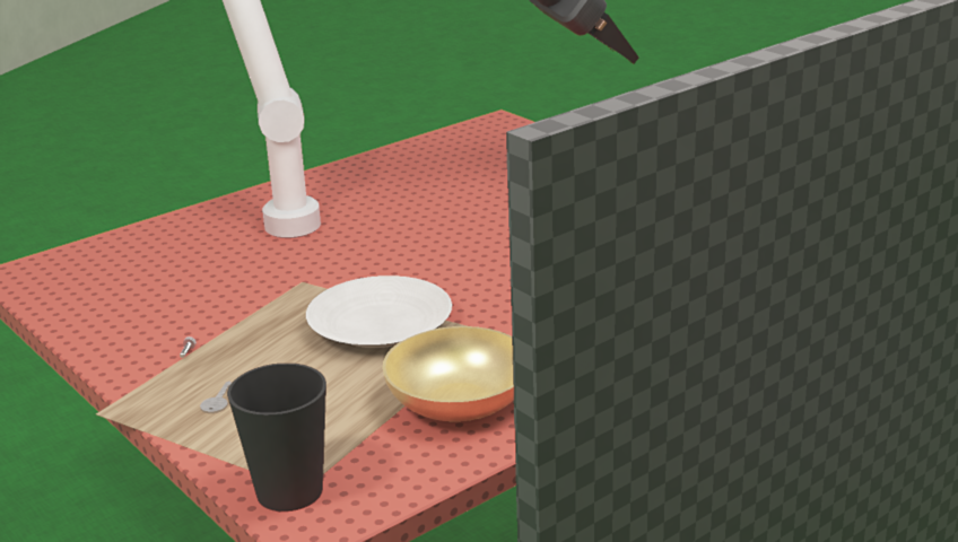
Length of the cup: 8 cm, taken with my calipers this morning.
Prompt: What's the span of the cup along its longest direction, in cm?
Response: 8 cm

